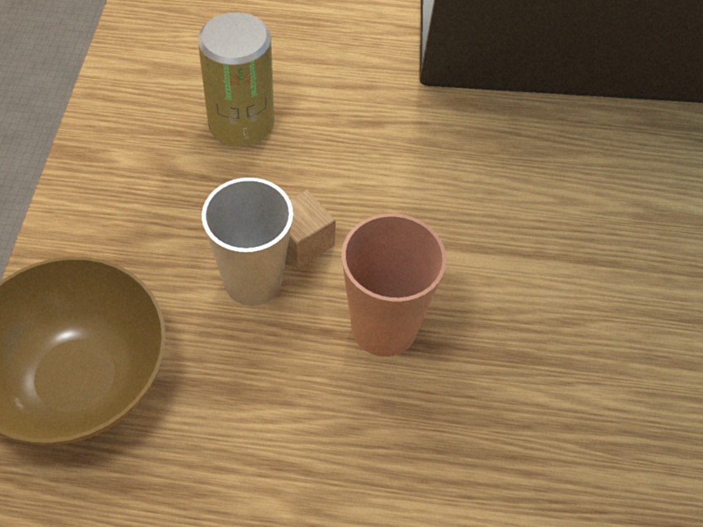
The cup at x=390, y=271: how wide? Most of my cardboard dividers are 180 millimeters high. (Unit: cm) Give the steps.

Distance from the camera ≈ 74.1 cm
Edge pixels: (347, 290), (441, 277)
Apparent size = √((441 - 347)² + (290 - 277)²) = 95 px
Focal length ≈ 960 px
True size = distance from the camera × apparent size / focal length = 74.1 × 95 / 960 = 7.3 cm
